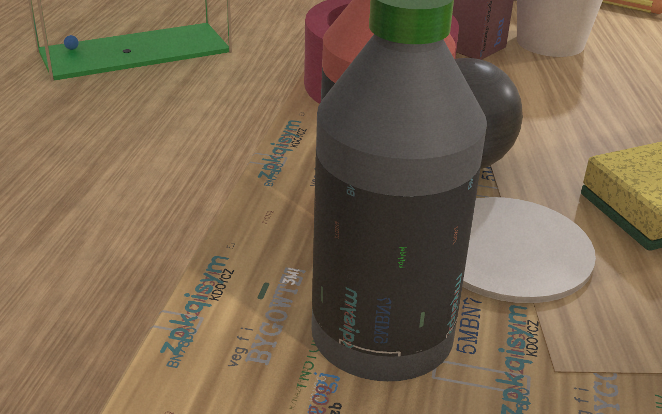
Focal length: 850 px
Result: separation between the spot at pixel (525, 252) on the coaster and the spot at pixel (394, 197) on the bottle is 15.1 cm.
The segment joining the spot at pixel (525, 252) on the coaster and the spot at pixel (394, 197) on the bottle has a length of 15.1 cm.
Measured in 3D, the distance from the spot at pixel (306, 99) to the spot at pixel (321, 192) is 25.8 cm.
